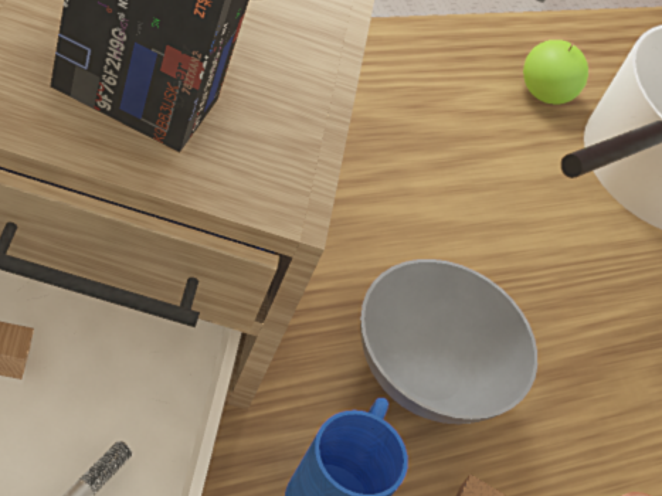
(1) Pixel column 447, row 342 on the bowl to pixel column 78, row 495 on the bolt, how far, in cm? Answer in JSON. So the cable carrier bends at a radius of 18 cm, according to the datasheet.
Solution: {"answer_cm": 35.9}
